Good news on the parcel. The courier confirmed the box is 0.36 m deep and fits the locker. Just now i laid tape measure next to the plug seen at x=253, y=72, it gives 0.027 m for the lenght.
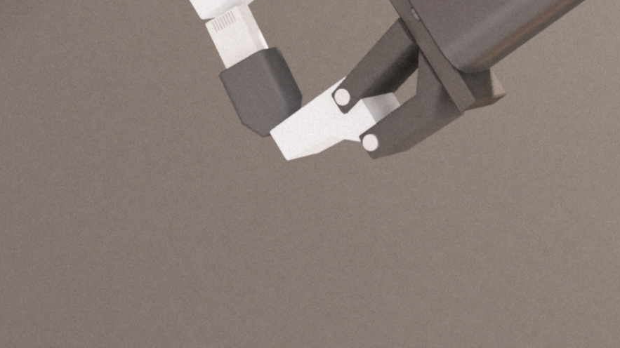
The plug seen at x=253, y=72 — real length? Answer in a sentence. Along its longest axis, the plug seen at x=253, y=72 measures 0.027 m.
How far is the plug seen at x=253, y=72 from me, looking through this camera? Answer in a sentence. Relative to the camera, the plug seen at x=253, y=72 sits at a depth of 0.599 m.
